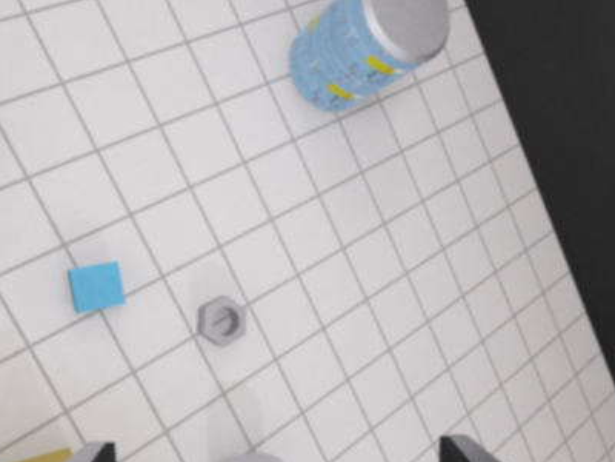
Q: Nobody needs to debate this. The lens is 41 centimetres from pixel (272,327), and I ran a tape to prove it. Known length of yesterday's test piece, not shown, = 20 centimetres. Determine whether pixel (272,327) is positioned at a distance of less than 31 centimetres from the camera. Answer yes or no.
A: no
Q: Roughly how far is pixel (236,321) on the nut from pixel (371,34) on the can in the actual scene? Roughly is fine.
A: 21 centimetres
